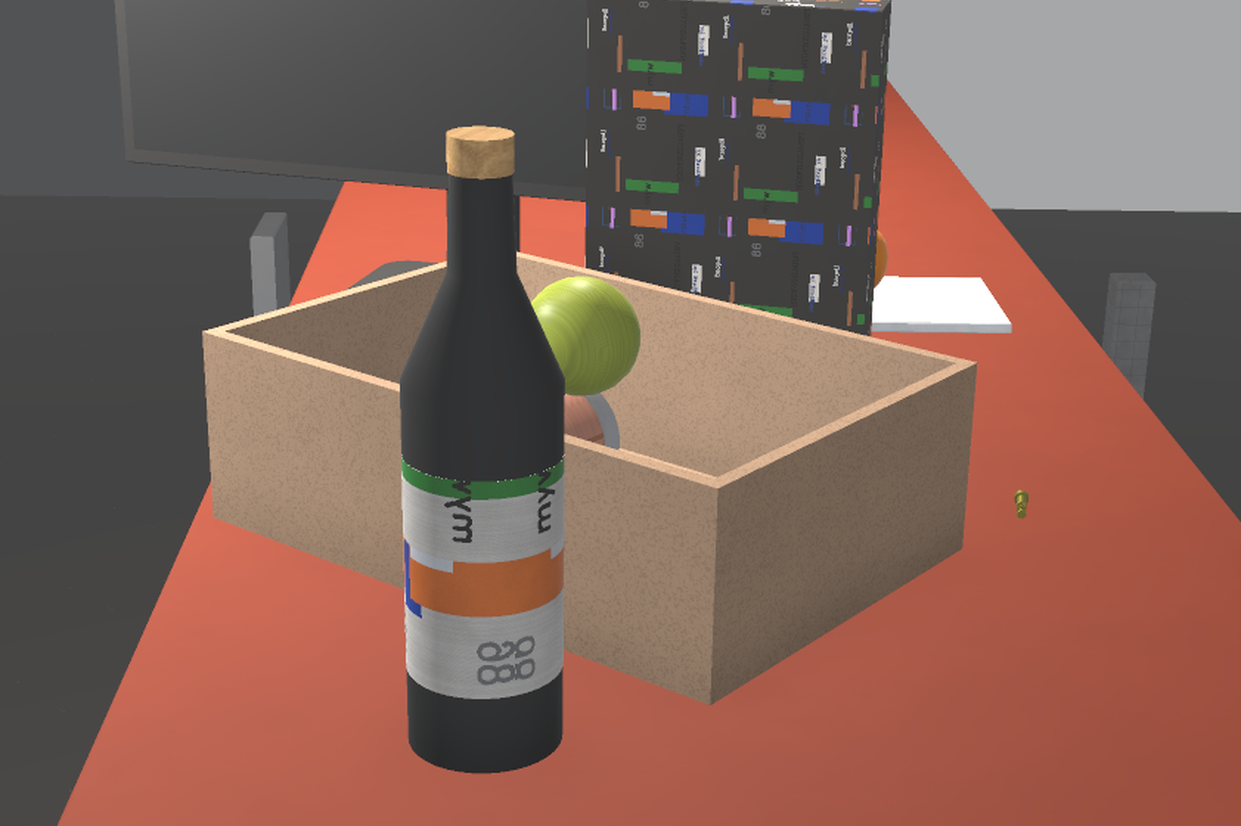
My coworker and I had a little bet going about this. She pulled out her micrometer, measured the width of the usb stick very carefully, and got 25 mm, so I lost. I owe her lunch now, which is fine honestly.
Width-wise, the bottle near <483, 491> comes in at 74 mm.
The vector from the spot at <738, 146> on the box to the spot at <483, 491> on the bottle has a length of 470 mm.
